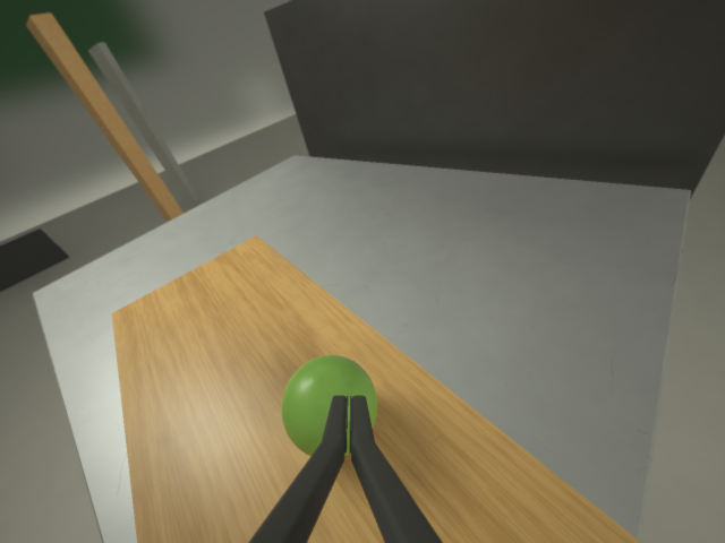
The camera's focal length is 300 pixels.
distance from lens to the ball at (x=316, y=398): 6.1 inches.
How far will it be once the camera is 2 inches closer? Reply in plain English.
It works out to 4.1 inches.

